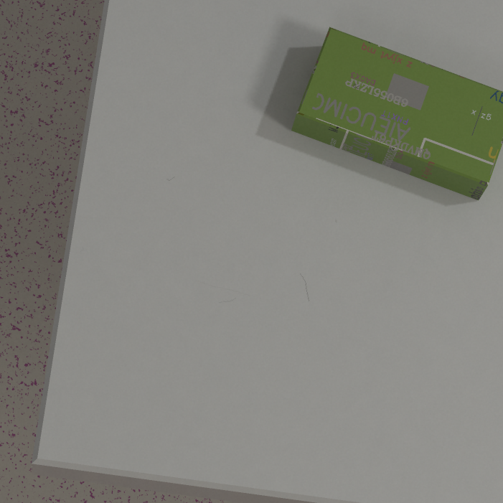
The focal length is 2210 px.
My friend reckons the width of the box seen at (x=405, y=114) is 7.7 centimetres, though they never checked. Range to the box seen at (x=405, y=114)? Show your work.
Physical size: about 4.4 cm
Edge pixels: (386, 166), (424, 62)
Size in pixels = sqrt((424 - 386)^2 + (166 - 62)^2) = 111 px
Depth = focal length * physical size / size in pixels = 2210 * 4.4 / 111 = 87.6 cm
